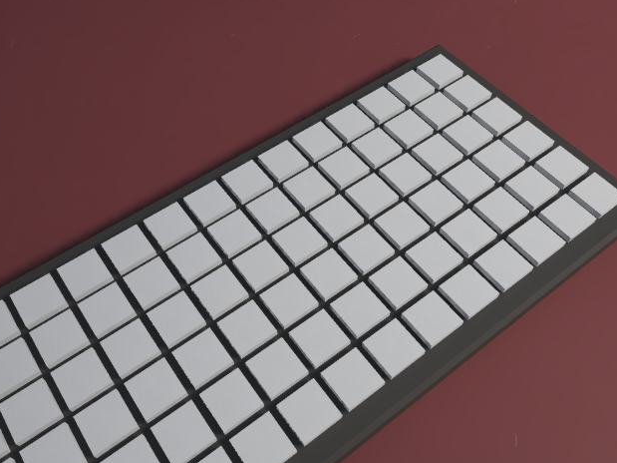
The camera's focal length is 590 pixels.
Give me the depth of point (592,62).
about 31.7 cm
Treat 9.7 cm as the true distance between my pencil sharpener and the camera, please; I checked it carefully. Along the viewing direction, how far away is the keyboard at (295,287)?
about 22.4 cm
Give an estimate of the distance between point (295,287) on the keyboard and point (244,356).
about 3.2 cm
